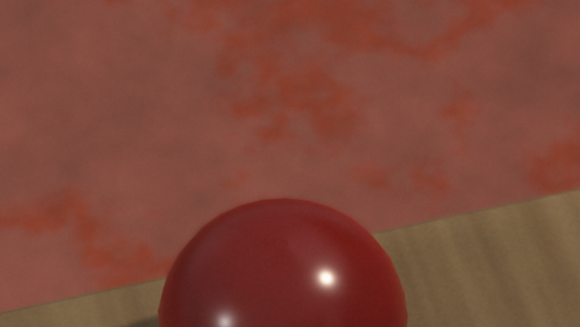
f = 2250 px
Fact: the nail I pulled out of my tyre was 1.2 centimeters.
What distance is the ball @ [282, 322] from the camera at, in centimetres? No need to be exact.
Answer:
37 centimeters
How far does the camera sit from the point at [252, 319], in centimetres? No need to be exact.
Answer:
37 centimeters
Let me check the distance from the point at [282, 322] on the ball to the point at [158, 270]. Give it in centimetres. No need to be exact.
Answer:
105 centimeters
